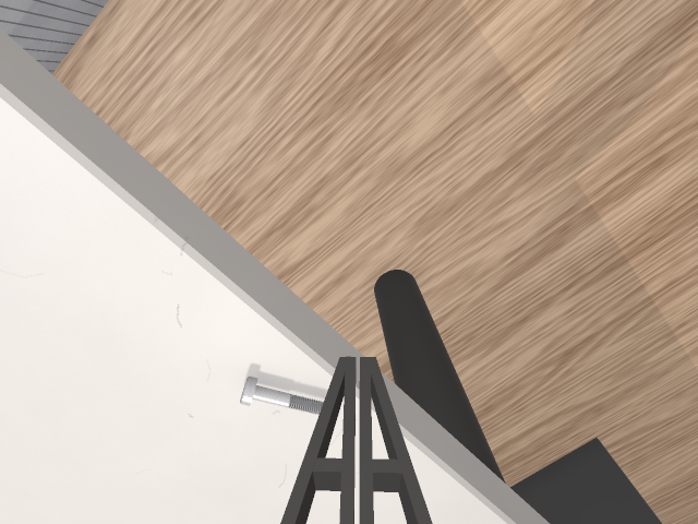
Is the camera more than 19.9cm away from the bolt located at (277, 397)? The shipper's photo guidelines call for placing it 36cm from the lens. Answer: No
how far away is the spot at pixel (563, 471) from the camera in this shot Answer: Maybe 104.8cm.
